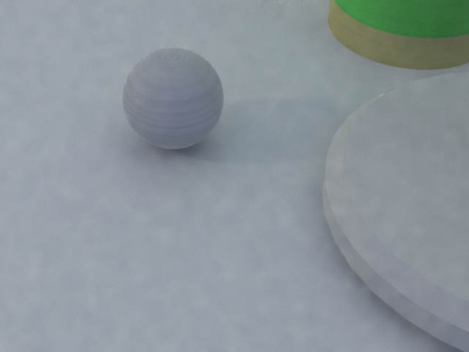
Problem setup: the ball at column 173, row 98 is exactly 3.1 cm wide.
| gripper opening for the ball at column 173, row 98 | 3.1 cm |
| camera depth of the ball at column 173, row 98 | 23.4 cm |
